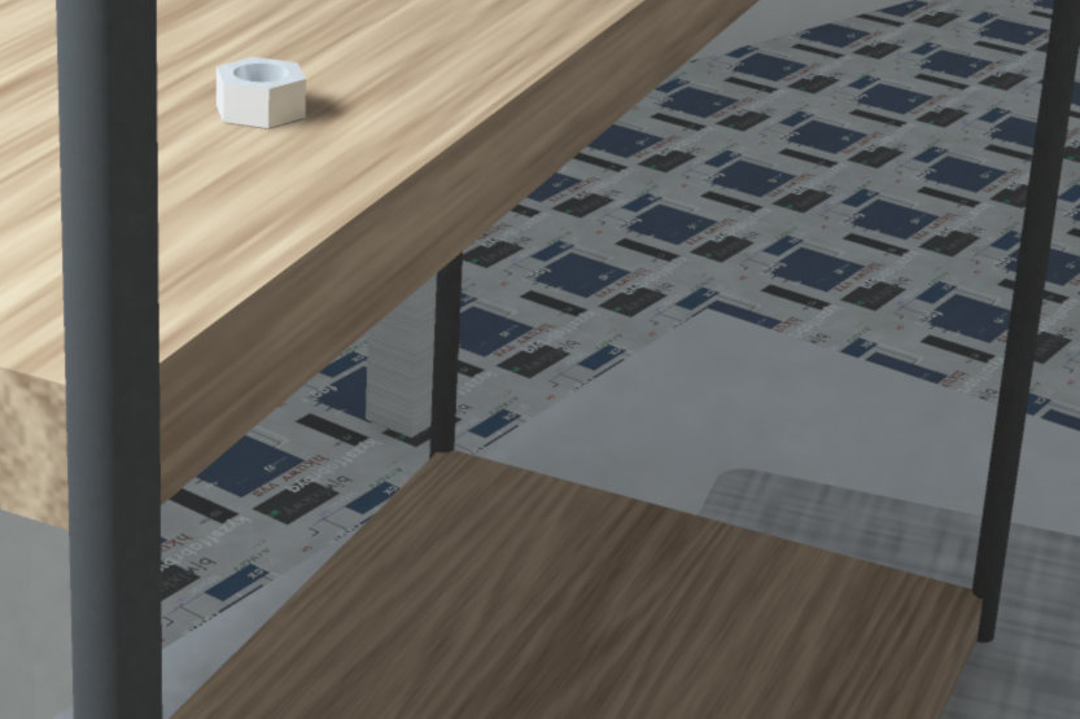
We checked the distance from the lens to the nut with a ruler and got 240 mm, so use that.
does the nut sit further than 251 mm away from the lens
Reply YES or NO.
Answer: NO
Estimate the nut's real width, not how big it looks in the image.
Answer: Approx. 9 mm
